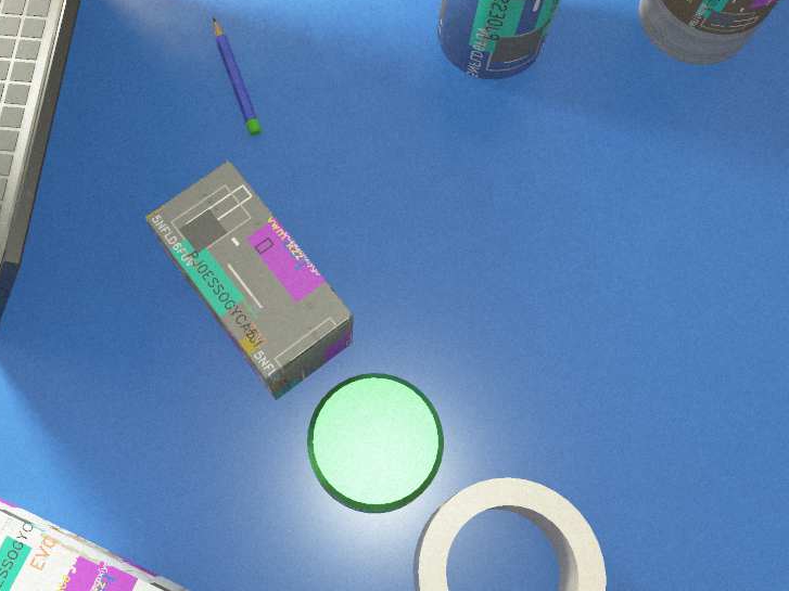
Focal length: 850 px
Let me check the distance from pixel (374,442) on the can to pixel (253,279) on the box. 4.9 inches
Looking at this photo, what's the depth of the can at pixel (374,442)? 20.7 inches
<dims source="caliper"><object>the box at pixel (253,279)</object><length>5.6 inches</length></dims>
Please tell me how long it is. 5.6 inches
